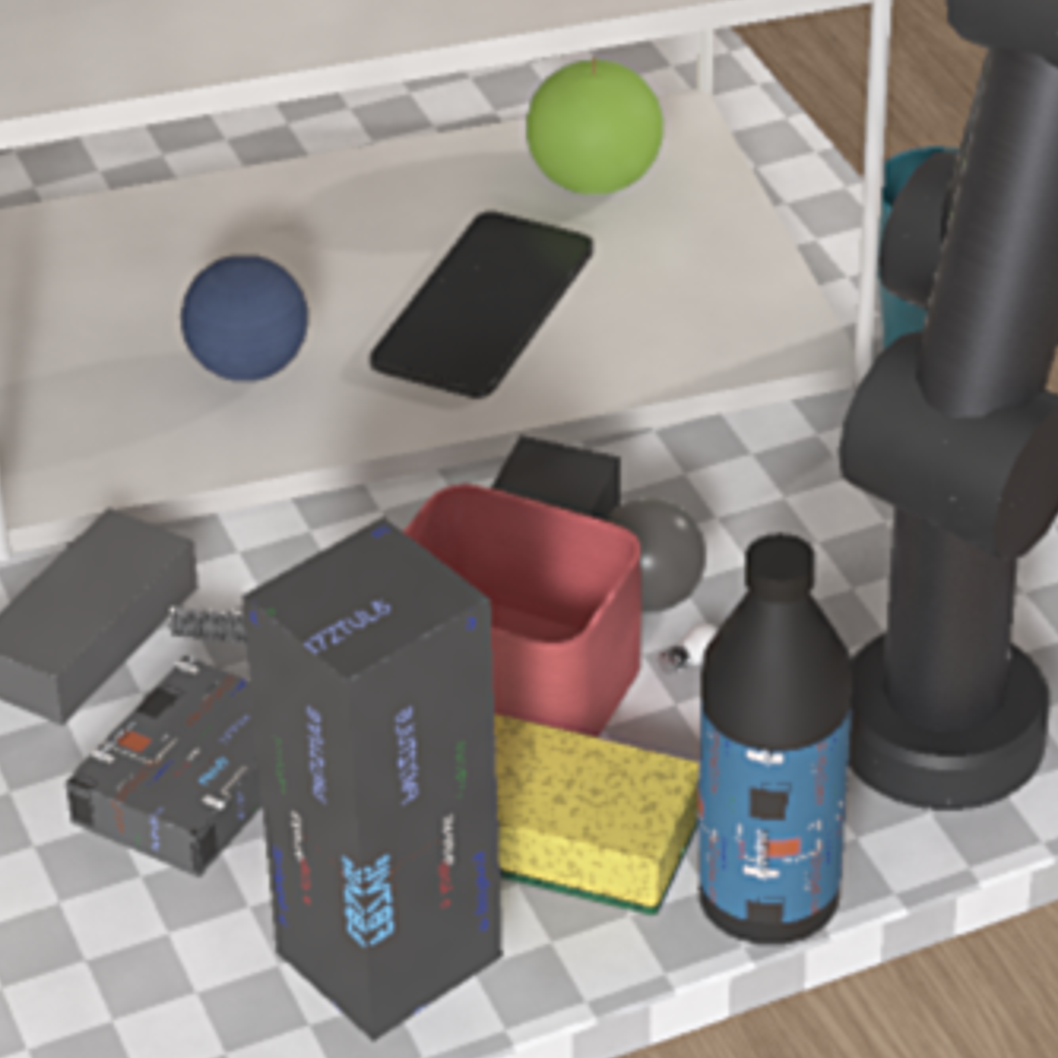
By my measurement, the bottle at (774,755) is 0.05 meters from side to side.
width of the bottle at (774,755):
0.05 meters
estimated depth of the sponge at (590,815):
1.28 meters
